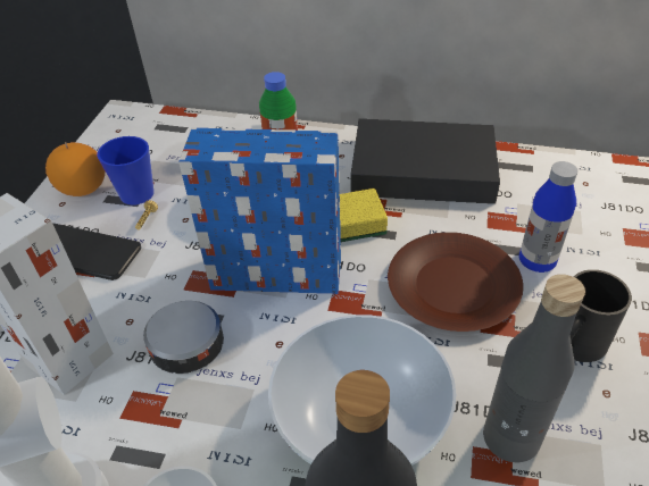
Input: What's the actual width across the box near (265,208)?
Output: Somewhere near 6.5 inches.
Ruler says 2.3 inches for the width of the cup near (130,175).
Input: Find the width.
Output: 2.3 inches
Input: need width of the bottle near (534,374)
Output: 2.3 inches
